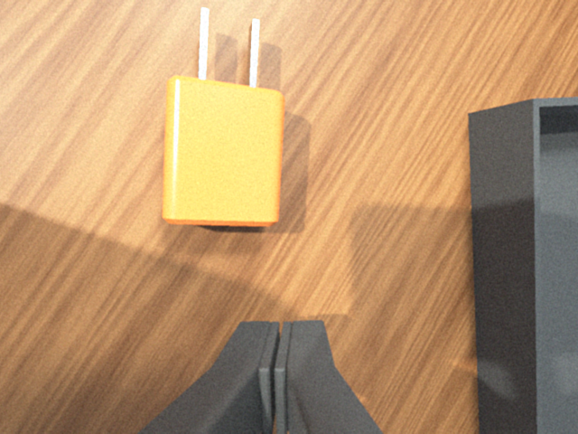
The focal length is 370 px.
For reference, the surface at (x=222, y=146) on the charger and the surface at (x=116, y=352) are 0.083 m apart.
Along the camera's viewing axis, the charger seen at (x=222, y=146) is 0.117 m out.
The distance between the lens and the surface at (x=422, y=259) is 0.169 m.
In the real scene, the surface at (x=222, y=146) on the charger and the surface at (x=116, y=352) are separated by 0.083 m, point to point.
